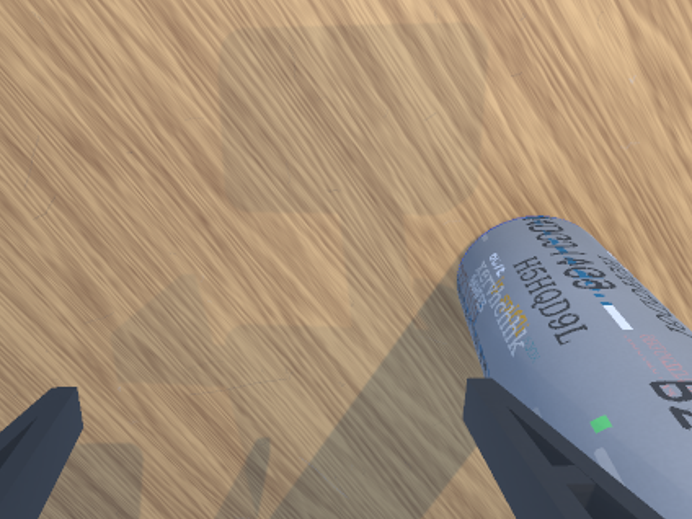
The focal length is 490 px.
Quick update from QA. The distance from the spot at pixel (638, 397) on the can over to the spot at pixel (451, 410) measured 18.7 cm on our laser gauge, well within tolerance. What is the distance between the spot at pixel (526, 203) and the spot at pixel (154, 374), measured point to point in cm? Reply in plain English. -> I get 25.2 cm.
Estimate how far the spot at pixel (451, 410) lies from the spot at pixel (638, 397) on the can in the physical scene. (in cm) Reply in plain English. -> 18.7 cm, going by the figure you gave.
